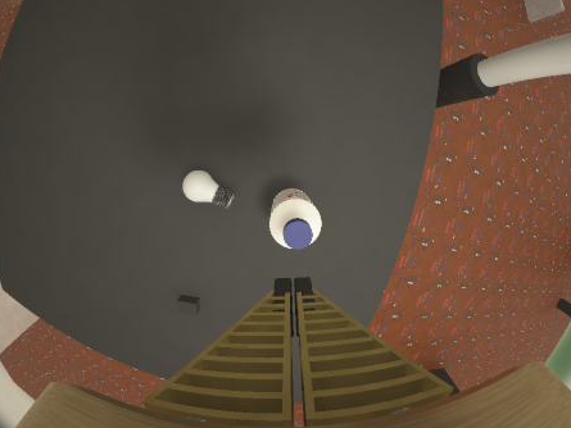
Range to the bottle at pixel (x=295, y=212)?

26.3 cm

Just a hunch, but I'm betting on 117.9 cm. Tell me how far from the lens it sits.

26.3 cm

